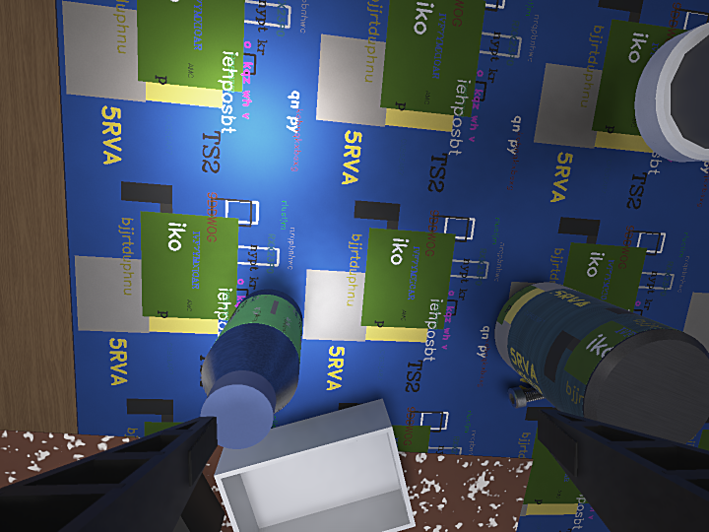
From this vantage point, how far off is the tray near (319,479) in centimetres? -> ~31 centimeters.
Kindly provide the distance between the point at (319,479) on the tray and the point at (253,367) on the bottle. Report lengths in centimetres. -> ~17.8 centimeters.
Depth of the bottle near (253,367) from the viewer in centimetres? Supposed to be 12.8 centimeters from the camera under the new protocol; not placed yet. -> ~18.1 centimeters.
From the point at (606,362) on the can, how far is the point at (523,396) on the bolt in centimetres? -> ~11.8 centimeters.
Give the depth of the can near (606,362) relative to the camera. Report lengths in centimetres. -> ~19.7 centimeters.
